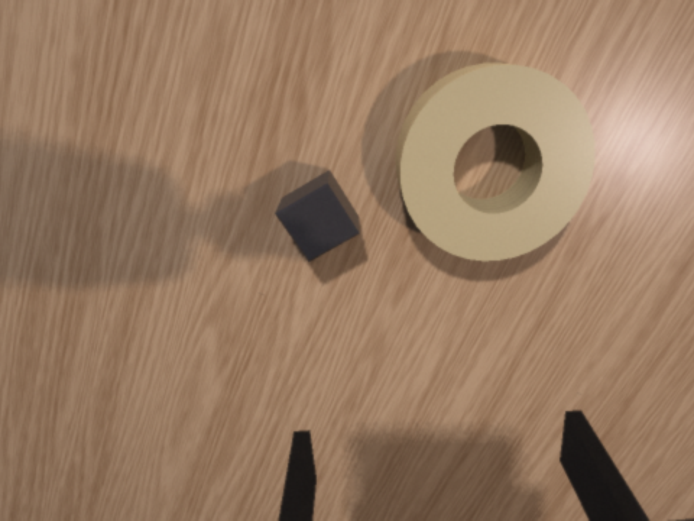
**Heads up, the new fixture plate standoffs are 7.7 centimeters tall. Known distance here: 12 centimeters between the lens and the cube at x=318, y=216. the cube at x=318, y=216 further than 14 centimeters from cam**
No

